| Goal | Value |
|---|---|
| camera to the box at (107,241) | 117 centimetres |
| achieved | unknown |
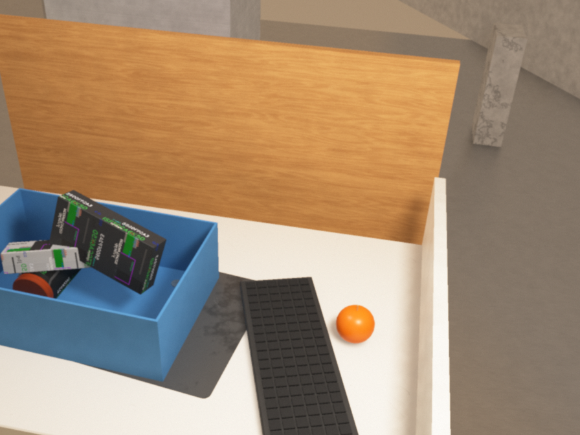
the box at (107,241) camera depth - 103 centimetres
